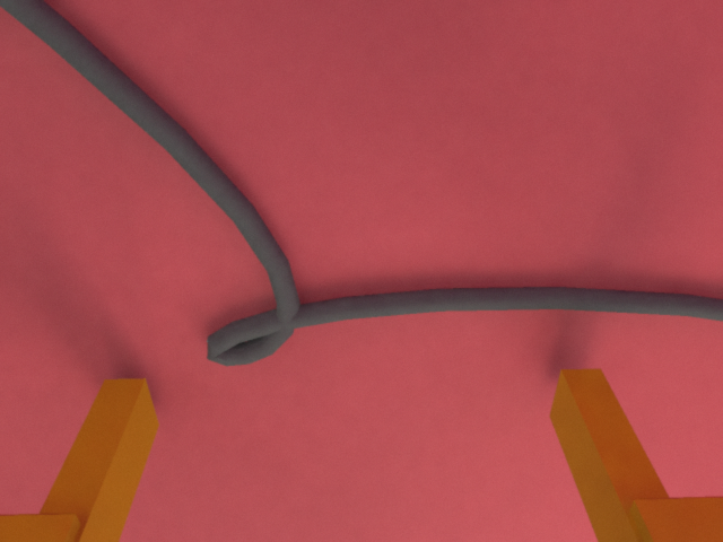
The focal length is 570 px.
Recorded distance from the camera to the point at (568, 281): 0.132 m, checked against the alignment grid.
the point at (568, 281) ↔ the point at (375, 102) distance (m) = 0.062
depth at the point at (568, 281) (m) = 0.132
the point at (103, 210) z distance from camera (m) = 0.116
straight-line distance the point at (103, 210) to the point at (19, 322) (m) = 0.037
